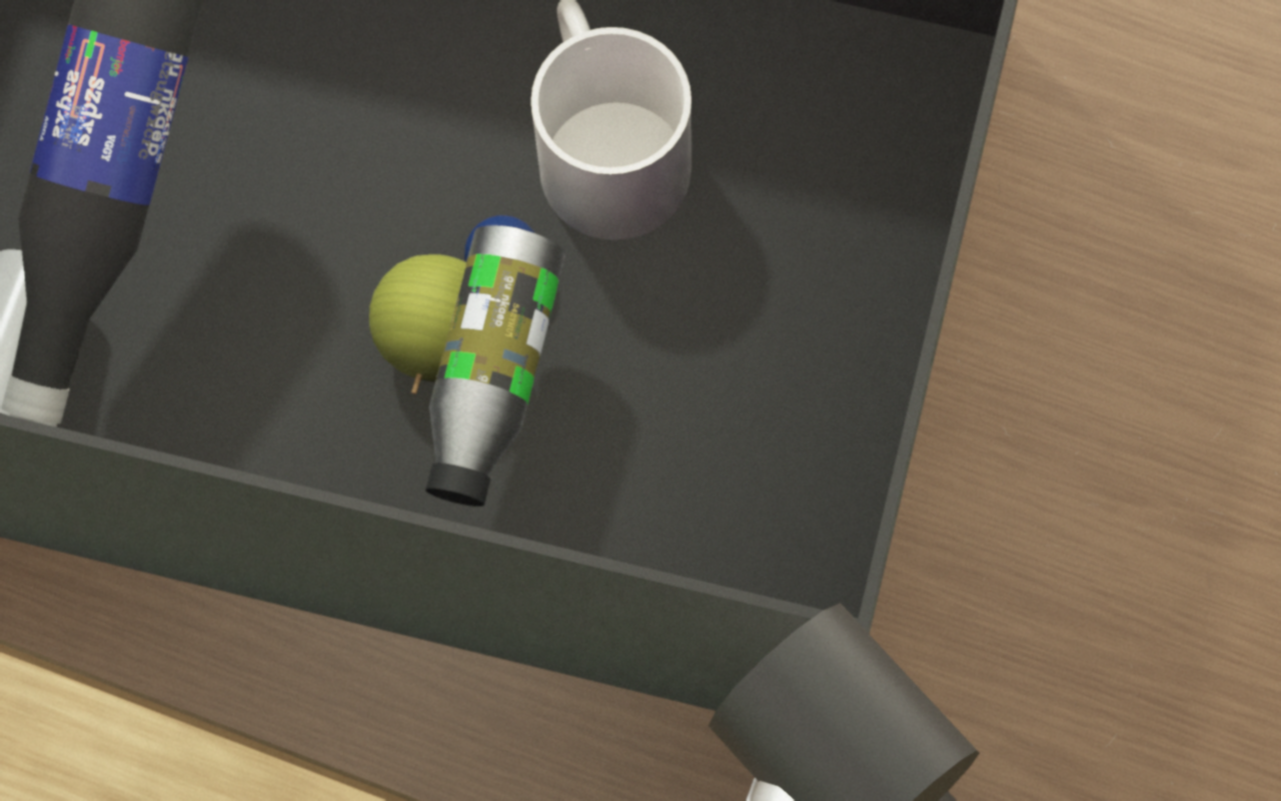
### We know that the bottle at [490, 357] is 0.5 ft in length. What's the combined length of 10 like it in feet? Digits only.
5

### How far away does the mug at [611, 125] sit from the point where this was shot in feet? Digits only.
6

